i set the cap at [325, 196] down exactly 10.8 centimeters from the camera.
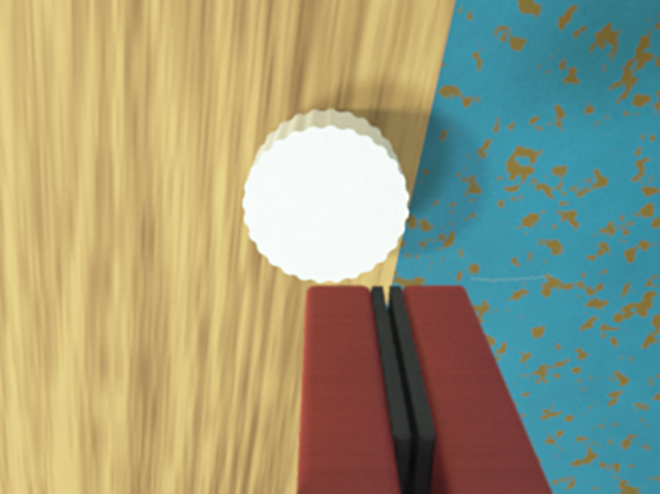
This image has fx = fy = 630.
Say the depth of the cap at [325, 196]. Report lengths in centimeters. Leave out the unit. 10.8
